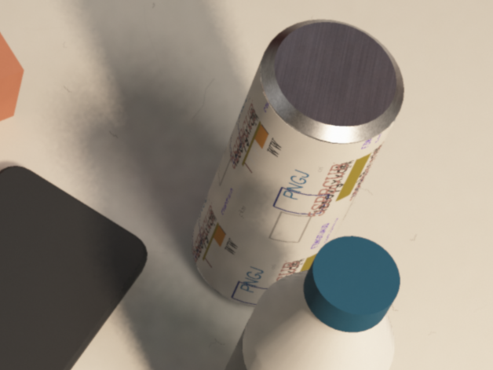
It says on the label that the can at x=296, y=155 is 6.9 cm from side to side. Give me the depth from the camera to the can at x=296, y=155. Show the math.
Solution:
Actual size = 6.9 cm, as given
Edges: (232, 133), (356, 194)
Size in the image = sqrt((356 - 232)^2 + (194 - 133)^2) = 138 px
Focal length ≈ 2110 px
Depth = focal length * actual size / size in the image = 2110 * 6.9 / 138 = 105.5 cm
